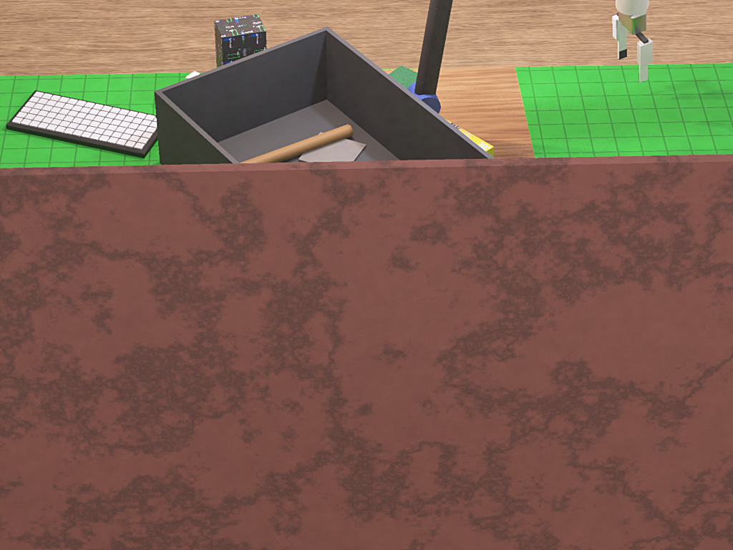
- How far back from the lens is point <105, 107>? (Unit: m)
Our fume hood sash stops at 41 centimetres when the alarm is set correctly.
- That's 3.94 metres.
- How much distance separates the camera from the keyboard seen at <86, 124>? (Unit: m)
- The depth is 3.9 metres.
